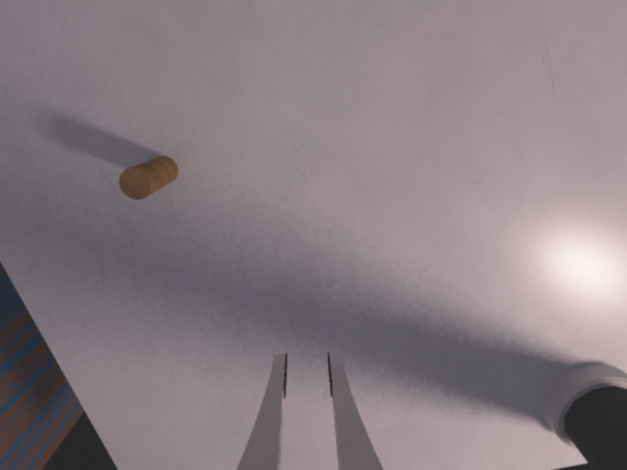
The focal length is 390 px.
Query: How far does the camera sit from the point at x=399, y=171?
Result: ~0.315m
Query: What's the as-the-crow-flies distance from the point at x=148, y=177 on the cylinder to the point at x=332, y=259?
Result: ~0.161m
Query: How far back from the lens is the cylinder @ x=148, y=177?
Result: ~0.26m
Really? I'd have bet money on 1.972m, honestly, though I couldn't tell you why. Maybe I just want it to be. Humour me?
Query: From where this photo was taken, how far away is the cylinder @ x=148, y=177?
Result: ~0.26m
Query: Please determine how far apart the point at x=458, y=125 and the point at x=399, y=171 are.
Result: ~0.056m
